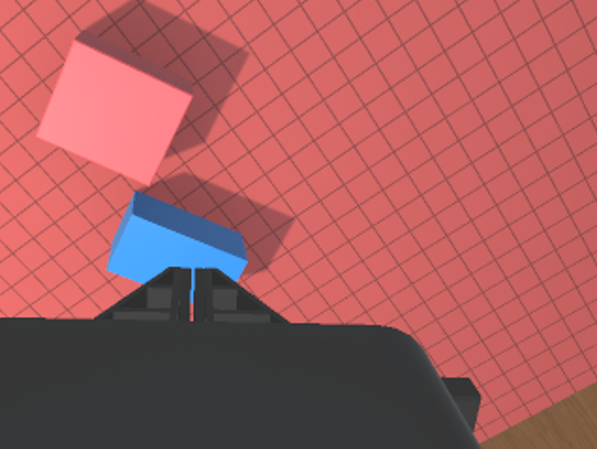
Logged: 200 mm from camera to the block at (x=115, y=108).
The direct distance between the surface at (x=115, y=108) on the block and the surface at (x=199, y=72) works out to 39 mm.
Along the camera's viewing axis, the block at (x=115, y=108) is 200 mm out.
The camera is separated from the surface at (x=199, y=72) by 226 mm.
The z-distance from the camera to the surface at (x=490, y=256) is 281 mm.
